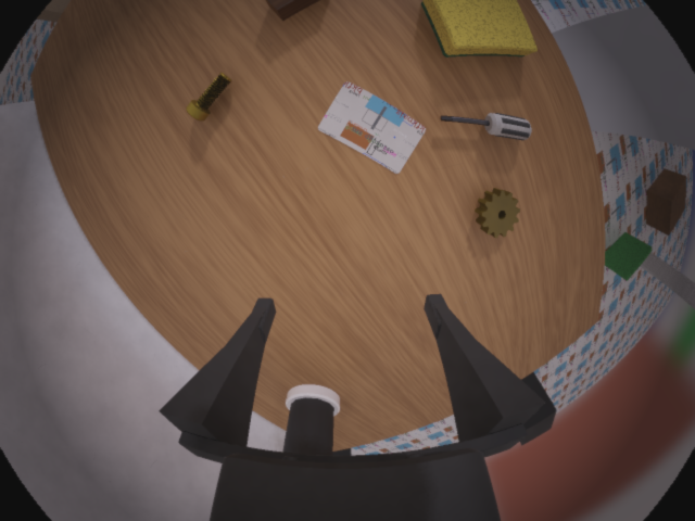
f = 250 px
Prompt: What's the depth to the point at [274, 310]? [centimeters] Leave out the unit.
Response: 13.7

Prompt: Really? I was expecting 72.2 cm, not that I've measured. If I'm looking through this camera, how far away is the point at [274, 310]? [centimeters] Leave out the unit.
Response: 13.7

